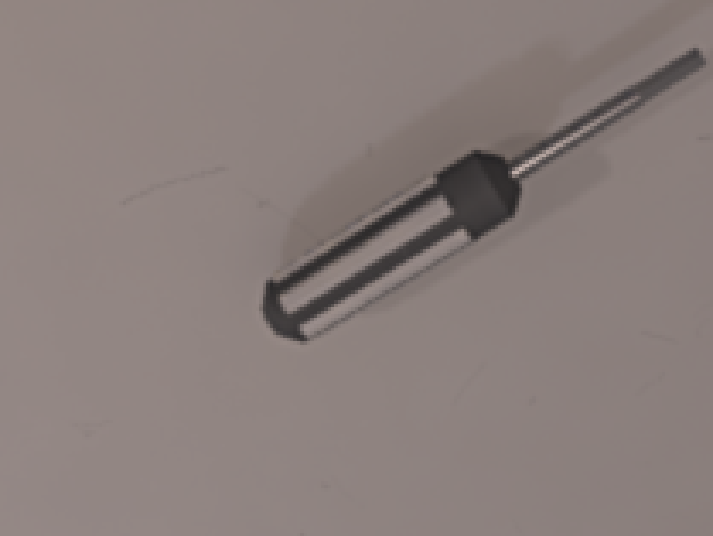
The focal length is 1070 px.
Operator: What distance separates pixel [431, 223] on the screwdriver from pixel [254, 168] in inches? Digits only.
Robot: 1.2
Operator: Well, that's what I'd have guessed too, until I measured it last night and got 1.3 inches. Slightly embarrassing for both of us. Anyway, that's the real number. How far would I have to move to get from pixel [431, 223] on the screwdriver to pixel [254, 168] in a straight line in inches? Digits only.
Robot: 1.3
